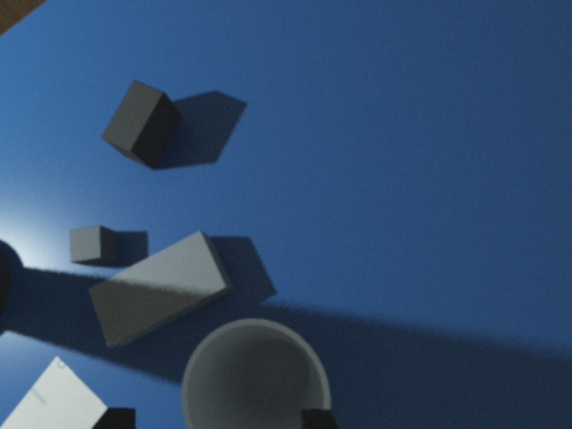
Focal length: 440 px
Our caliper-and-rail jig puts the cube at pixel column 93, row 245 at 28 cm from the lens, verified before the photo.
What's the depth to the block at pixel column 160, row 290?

27 cm

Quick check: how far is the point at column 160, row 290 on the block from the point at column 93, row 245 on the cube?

5.6 cm

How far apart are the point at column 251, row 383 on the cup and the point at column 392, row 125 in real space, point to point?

18.9 cm

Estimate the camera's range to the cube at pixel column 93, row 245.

28 cm

